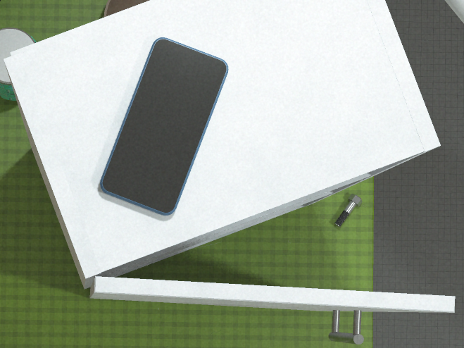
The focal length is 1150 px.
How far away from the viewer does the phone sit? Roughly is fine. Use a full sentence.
Seen from the camera, the phone lies at a depth of 98 cm.

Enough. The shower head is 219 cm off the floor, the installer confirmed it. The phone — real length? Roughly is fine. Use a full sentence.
The longest visible dimension of the phone is 14 cm.

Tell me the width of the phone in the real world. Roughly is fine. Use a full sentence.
The span of the phone from edge to edge is 7 cm.

